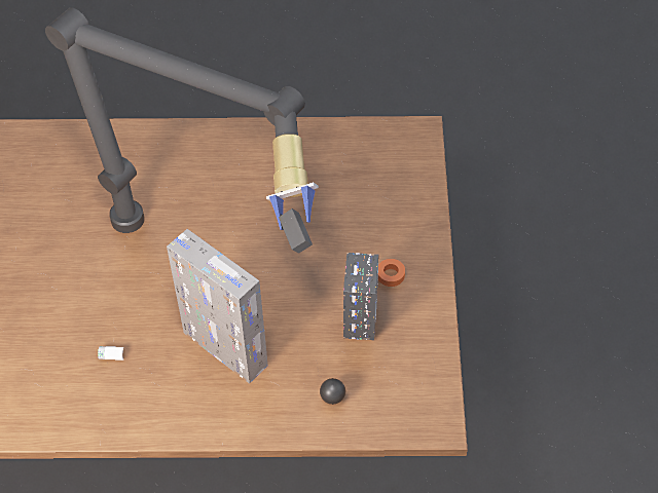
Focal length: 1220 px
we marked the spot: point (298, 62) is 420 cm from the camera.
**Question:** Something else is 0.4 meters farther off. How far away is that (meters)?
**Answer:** 4.6 meters

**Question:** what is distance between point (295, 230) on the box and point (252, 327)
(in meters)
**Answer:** approx. 0.21 meters

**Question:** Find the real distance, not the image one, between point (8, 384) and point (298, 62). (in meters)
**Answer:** approx. 2.05 meters

